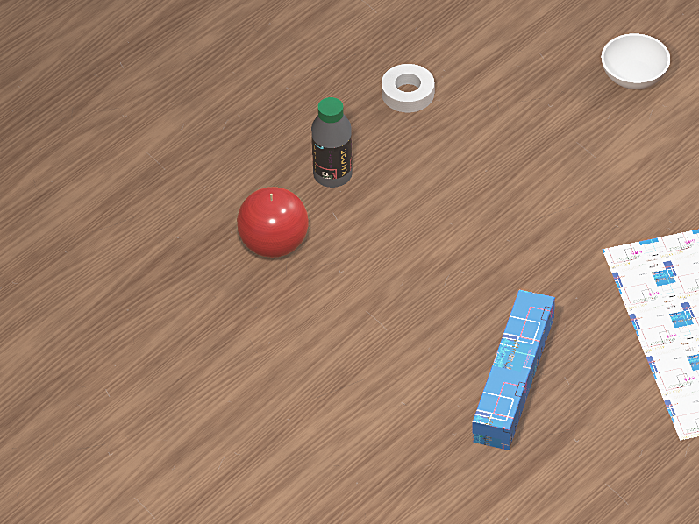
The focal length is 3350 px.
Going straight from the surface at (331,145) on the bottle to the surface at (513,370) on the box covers 0.38 m.
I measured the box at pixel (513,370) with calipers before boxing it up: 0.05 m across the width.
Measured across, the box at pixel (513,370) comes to 0.05 m.
